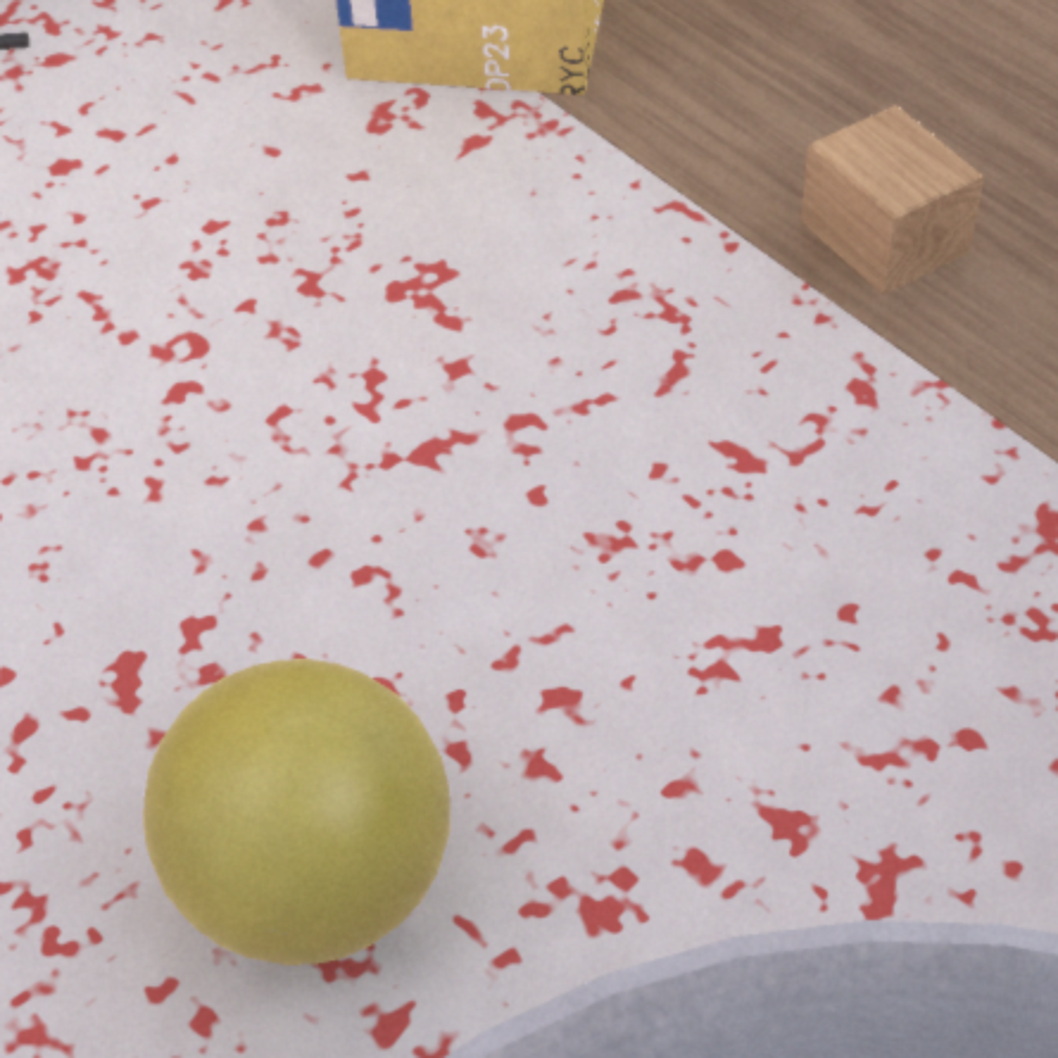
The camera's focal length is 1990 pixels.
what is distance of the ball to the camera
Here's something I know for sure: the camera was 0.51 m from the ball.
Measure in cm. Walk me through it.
Distance ≈ 51.0 cm (as stated)
Answer: 51.0 cm
